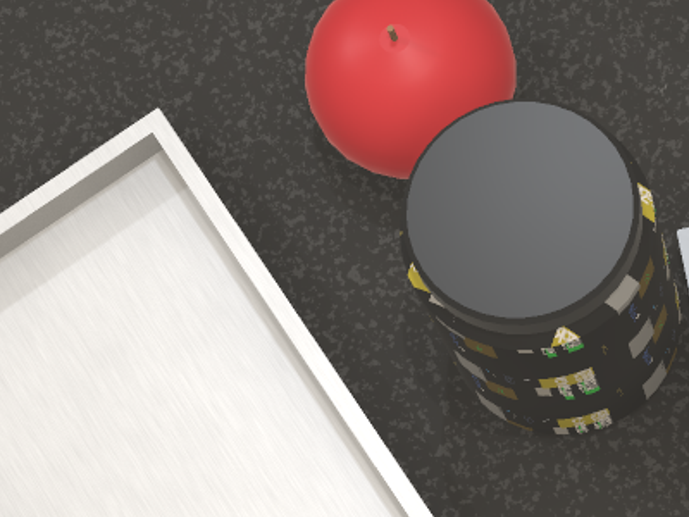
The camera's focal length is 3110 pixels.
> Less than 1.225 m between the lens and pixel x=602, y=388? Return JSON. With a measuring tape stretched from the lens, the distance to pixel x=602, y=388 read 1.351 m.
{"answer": false}
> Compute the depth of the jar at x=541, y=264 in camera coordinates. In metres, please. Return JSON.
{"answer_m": 1.26}
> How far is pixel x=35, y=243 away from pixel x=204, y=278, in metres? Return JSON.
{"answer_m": 0.086}
